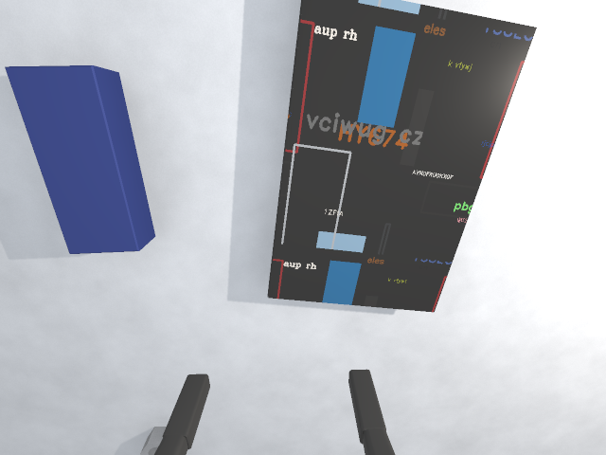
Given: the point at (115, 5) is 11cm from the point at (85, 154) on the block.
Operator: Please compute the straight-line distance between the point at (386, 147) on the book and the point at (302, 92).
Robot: about 7.8cm
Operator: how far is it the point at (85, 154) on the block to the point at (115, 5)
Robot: 11cm
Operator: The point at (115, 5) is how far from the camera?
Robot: about 20.7cm
